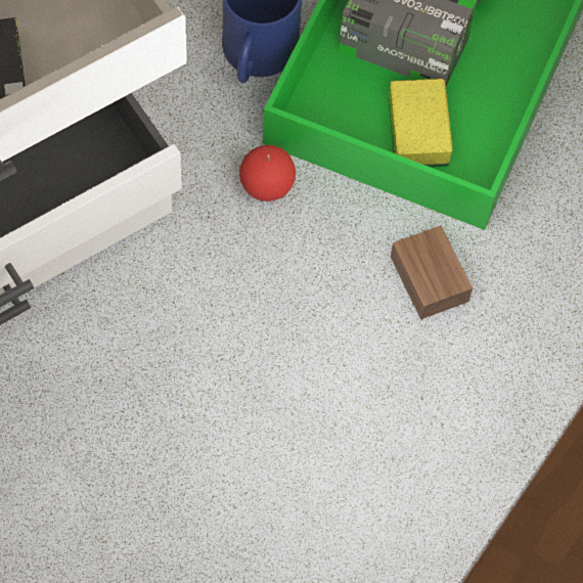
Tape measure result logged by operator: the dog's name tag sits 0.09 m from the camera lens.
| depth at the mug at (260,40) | 2.06 m. |
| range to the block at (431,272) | 2 m. |
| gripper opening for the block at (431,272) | 0.06 m. |
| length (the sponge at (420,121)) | 0.1 m. |
